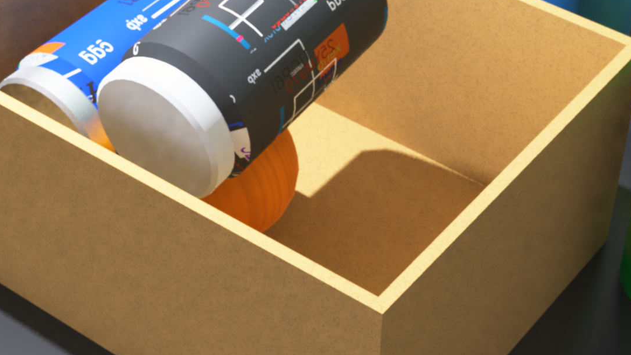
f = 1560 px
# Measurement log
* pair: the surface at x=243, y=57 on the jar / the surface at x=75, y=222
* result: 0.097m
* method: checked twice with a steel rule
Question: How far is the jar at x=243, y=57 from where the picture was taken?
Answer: ~0.614m

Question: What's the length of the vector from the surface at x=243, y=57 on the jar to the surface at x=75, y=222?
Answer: 0.097m

